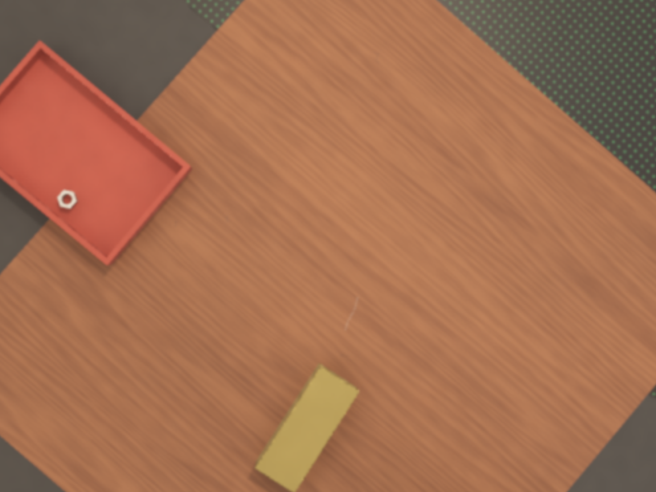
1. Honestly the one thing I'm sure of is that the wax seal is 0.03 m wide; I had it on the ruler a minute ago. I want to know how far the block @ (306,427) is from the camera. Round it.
0.43 m.
